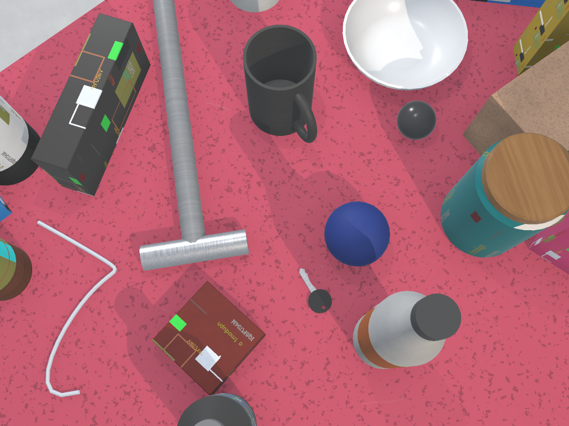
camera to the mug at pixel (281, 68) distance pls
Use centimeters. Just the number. 66.4
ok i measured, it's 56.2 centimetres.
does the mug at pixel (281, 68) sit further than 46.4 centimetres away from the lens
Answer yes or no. yes
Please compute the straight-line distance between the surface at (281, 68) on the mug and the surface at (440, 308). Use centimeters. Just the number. 31.2
